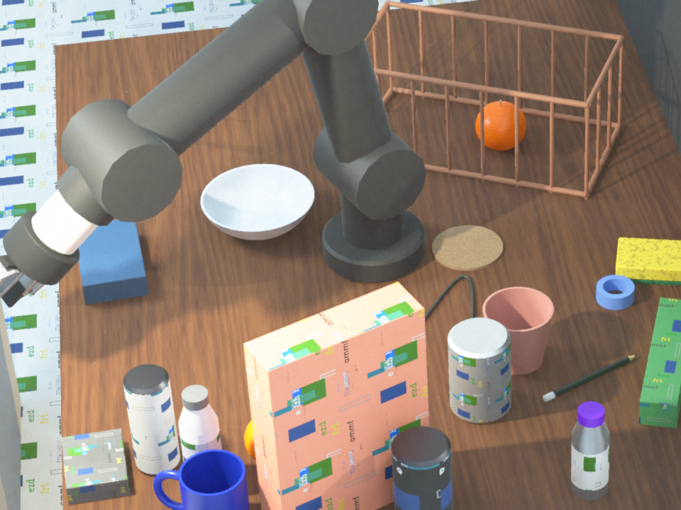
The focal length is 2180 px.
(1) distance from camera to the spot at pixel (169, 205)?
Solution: About 2.99 meters
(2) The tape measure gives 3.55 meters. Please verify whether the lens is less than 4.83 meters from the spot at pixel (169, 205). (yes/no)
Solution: Yes
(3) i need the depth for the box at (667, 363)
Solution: About 3.1 meters
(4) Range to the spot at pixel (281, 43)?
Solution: About 3.03 meters
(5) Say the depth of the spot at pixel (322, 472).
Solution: About 2.87 meters
